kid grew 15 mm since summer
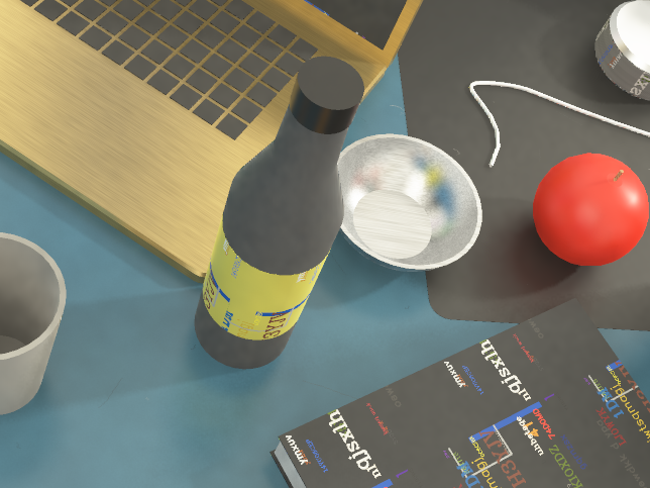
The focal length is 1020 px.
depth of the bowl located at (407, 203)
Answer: Estimated at 710 mm.
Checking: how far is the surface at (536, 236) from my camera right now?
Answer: I'd estimate 727 mm.
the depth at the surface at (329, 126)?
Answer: Depth: 447 mm.
